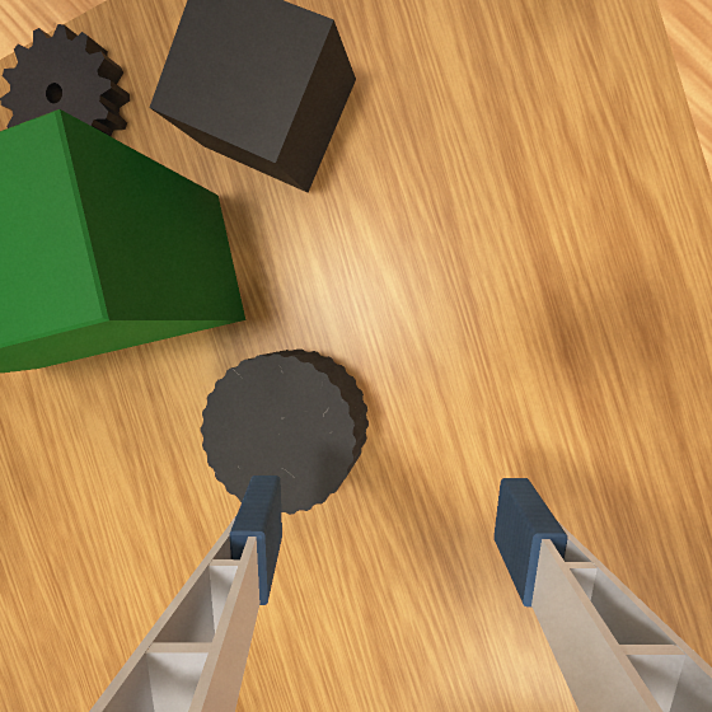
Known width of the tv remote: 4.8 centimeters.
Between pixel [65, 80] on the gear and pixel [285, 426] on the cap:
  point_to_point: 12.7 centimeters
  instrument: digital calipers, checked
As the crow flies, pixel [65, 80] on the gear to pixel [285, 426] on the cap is 12.7 centimeters.
